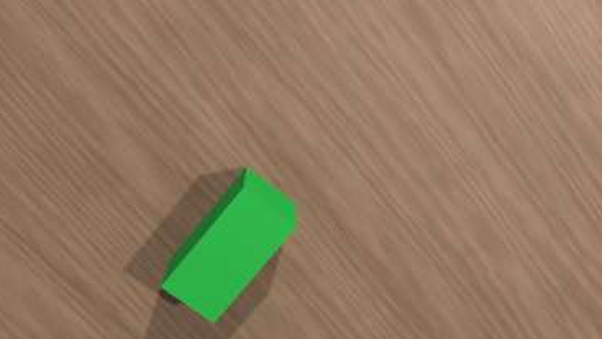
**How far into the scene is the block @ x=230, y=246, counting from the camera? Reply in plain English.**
Close to 36.9 cm.

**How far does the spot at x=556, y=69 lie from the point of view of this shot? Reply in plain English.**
Depth: 37.9 cm.

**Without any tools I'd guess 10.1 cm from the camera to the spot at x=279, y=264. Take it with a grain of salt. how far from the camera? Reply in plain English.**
It's roughly 40.6 cm from the lens.

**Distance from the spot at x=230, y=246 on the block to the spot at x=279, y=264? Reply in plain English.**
Roughly 4.4 cm in a straight line.

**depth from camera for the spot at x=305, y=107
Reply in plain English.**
I'd estimate 38.2 cm.

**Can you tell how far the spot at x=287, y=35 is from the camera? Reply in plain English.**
It's roughly 37.2 cm from the lens.

